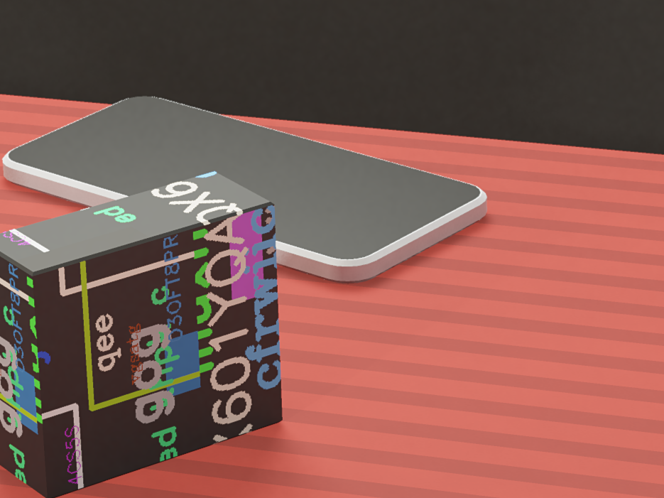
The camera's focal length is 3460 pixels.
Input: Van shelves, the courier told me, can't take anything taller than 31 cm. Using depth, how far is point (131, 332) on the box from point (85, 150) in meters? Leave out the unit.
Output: 0.224
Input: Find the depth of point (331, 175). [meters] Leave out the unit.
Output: 1.136
